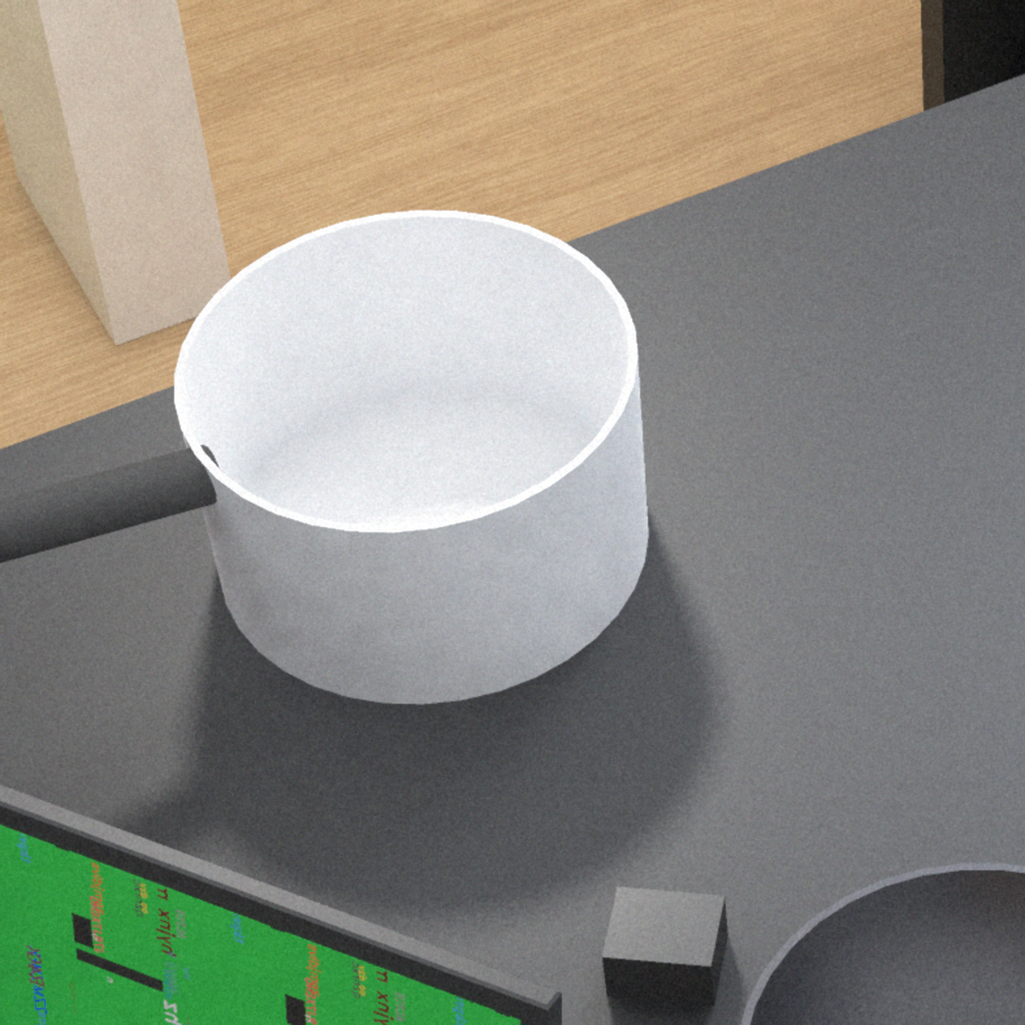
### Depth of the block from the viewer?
1.37 meters.

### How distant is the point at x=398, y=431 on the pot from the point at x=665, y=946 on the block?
0.3 meters.

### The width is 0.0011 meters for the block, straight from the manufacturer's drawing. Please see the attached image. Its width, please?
I think there's been a mix-up: it looks like 0.04 meters, not 0.0011 meters.

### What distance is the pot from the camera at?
1.57 meters.

